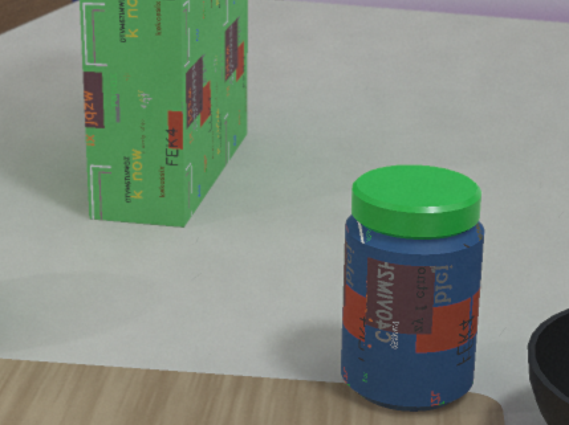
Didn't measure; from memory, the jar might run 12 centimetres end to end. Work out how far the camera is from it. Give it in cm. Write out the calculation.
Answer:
True size ≈ 11.0 cm
Opposite edges: (407, 411), (417, 165)
Apparent size = √((417 − 407)² + (411 − 165)²) = 246 px
Focal length ≈ 1300 px
Distance from the camera = focal length × true size ÷ apparent size = 1300 × 11.0 ÷ 246 = 58.1 cm
